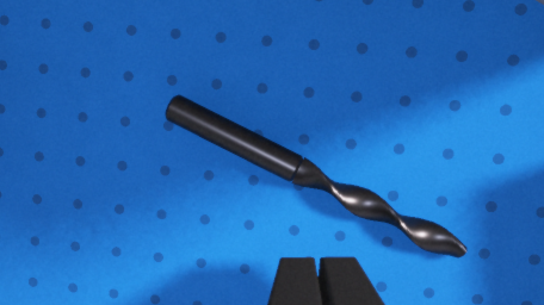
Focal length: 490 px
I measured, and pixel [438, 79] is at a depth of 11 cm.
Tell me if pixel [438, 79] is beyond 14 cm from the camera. no
